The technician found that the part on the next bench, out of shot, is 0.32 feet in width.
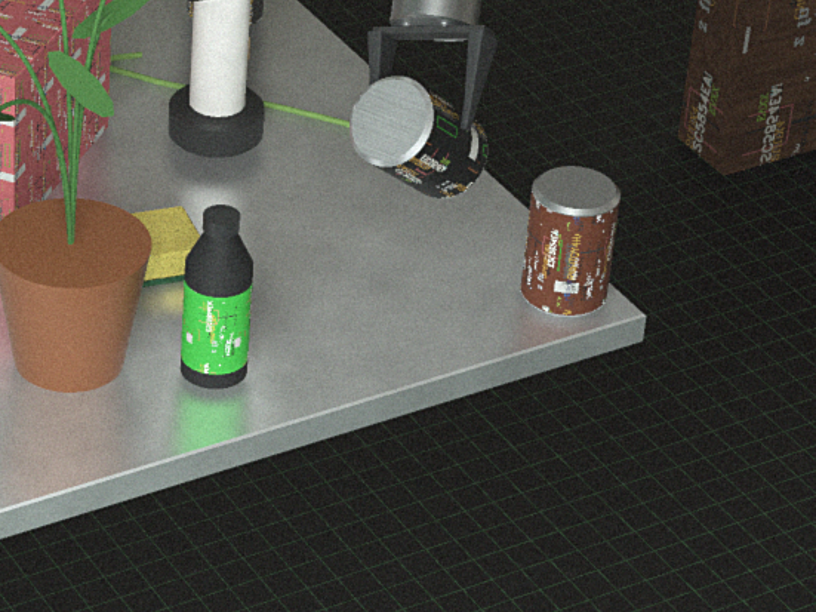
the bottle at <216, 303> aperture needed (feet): 0.2
